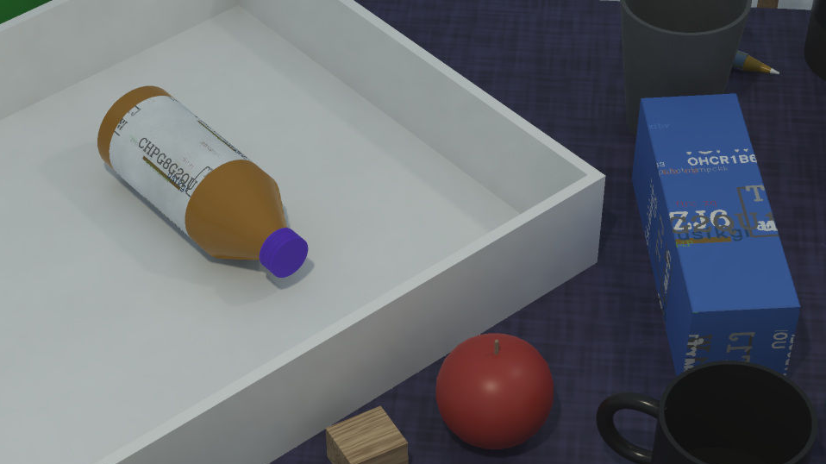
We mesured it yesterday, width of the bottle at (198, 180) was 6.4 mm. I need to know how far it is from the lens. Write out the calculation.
6.4 mm can't be right, so I'll go by the picture.
Real span ≈ 6.4 cm
Edge pixels: (175, 224), (236, 149)
Span in the image = √((236 - 175)² + (224 - 149)²) = 97 px
Focal length ≈ 1820 px
Distance from the camera = focal length × real span / span in the image = 1820 × 6.4 / 97 = 120.1 cm
